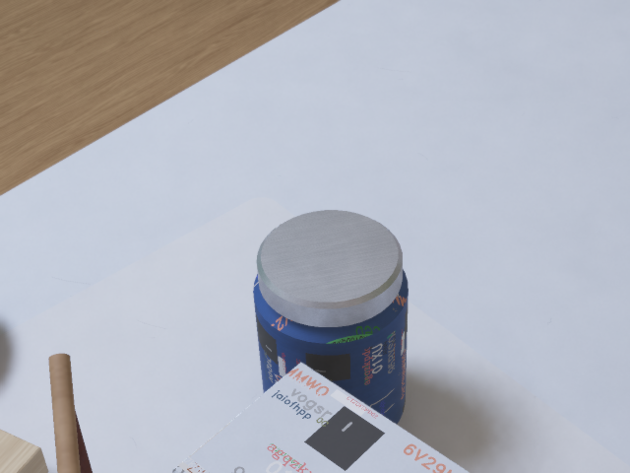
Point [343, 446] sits 17.1 in from the camera.
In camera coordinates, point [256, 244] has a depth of 25.2 in.
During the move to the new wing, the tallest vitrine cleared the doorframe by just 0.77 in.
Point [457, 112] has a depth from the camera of 28.9 in.
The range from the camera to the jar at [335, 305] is 18 in.
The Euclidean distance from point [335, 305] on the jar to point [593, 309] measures 7.7 in.
